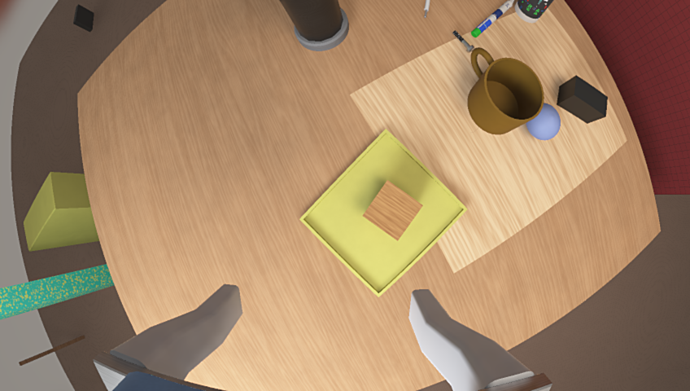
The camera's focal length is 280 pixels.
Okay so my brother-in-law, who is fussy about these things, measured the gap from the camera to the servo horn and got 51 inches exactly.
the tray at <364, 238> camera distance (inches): 16
